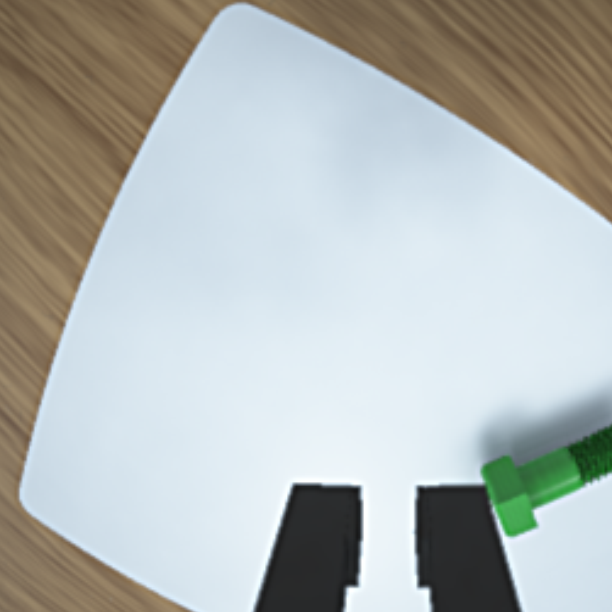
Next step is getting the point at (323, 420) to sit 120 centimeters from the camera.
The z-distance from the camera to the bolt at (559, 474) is 17.2 centimeters.
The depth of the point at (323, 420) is 20.5 centimeters.
